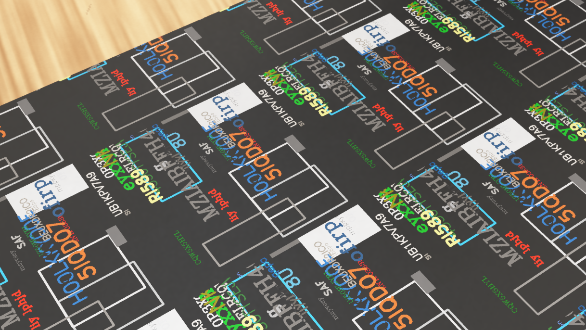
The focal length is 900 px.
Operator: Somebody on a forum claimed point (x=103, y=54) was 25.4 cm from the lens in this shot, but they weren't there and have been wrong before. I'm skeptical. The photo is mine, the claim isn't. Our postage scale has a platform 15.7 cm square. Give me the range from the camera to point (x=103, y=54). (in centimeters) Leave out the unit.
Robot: 29.1
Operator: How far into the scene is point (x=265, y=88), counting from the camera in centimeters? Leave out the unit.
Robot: 26.1
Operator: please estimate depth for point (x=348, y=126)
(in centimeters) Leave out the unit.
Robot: 25.1
